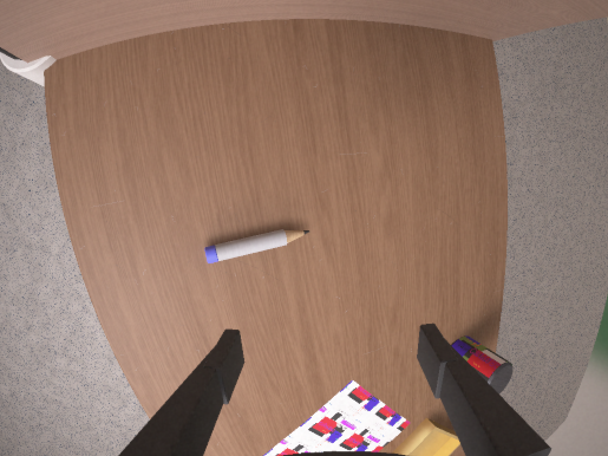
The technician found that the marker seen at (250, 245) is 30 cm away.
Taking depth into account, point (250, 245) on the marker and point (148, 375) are 19 cm apart.
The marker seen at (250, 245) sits 30 cm from the camera.
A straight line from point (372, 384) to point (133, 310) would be 32 cm long.
